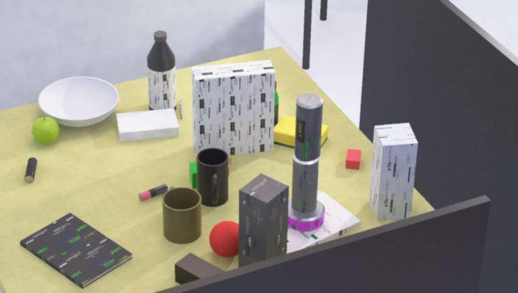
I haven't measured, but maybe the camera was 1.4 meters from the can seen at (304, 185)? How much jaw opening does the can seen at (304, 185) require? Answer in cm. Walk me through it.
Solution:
Distance from the camera ~ 274.6 cm
Opposite edges: (292, 183), (317, 184)
Span in the image = sqrt((317 - 292)**2 + (184 - 183)**2) = 25 px
Focal length ~ 1340 px
True span = distance from the camera * span in the image / focal length = 274.6 * 25 / 1340 = 5.1 cm
